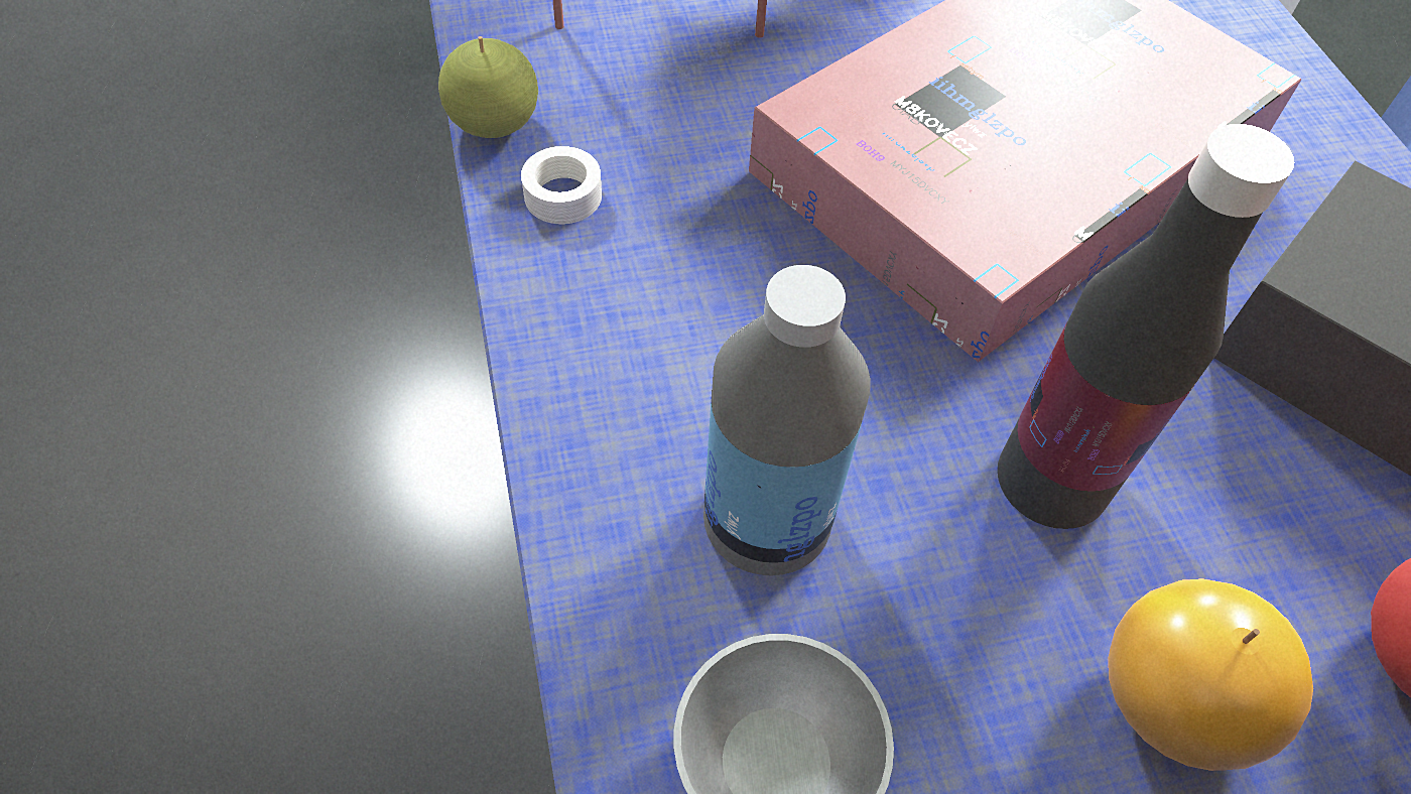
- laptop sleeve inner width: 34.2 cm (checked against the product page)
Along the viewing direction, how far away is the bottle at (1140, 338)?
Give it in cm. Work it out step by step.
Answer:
Real size: about 5.9 cm
Opposite edges: (1088, 282), (1207, 366)
Size in pixels = sqrt((1207 - 1088)^2 + (366 - 282)^2) = 146 px
Focal length: about 1070 px
Distance from the camera = focal length * real size / size in pixels = 1070 * 5.9 / 146 = 43.2 cm
